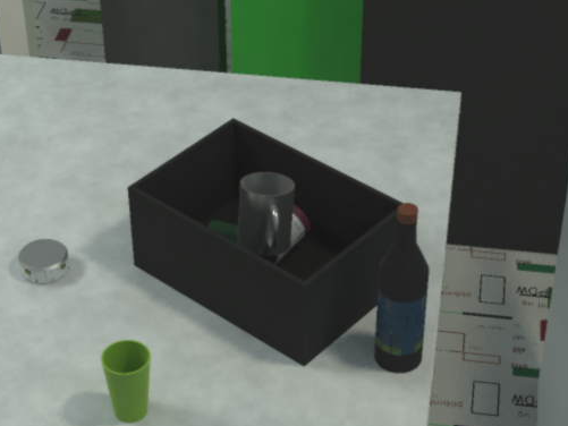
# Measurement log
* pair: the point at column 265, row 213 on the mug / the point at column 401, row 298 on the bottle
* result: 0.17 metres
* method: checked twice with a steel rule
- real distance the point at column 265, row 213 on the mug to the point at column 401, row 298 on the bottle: 0.17 metres
